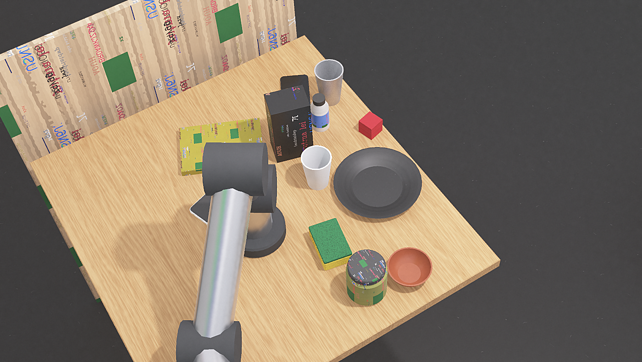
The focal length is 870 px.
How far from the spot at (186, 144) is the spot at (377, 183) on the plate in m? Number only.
0.47
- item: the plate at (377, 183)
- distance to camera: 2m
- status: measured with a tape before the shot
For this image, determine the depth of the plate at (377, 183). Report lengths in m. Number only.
2
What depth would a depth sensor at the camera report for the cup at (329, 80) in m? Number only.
2.06
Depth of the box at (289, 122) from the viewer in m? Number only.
1.95
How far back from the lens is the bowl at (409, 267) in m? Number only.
1.87
